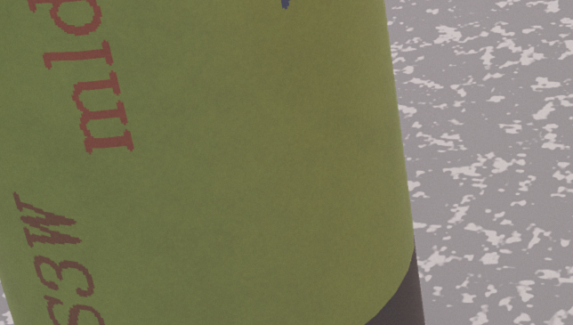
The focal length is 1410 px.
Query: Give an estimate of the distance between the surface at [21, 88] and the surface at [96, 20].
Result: Around 0.018 metres.
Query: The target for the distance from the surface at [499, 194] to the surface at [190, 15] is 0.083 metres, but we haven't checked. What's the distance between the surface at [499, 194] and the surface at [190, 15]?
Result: Around 0.157 metres.
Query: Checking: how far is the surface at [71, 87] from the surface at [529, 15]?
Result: Around 0.237 metres.
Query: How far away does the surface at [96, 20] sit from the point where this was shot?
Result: Around 0.196 metres.
